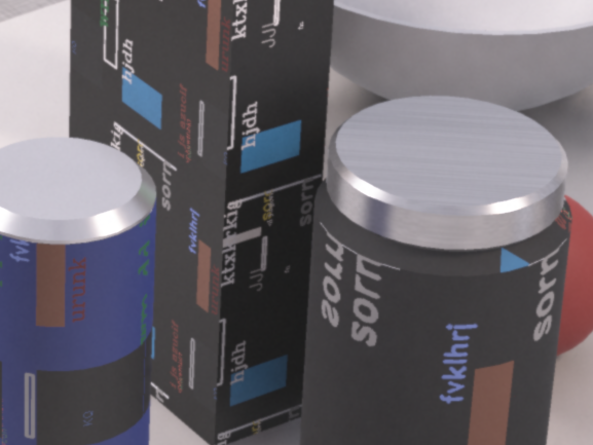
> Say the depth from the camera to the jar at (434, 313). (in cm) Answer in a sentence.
The jar at (434, 313) has a depth from the camera of 83 centimetres.
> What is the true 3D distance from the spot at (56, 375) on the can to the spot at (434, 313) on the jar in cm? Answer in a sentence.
From the spot at (56, 375) on the can to the spot at (434, 313) on the jar it is 11.5 centimetres.
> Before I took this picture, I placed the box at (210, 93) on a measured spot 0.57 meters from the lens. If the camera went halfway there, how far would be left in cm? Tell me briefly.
Going by the figure you gave, it's 28.5 centimetres.
